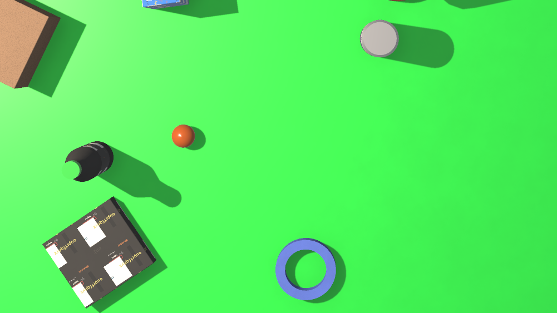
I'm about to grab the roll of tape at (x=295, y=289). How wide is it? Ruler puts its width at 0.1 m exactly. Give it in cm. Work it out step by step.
Physical size ≈ 10.0 cm (given)
No estimate is needed, so the answer is 10.0 cm.
